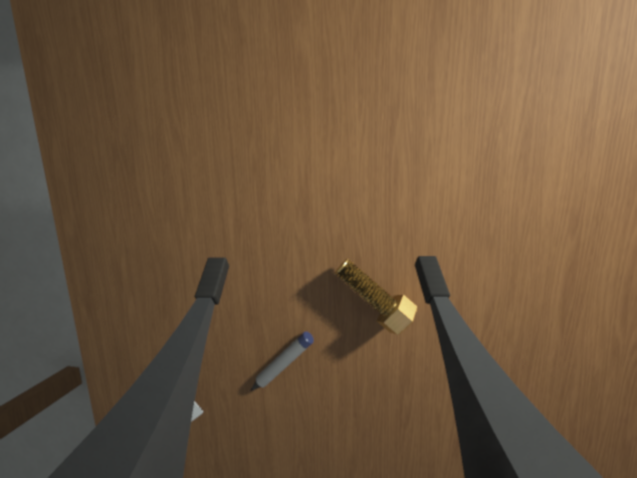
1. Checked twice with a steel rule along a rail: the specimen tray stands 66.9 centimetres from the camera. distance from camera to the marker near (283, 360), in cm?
Estimated at 28.8 centimetres.
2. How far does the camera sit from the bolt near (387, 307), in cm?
The depth is 24.8 centimetres.
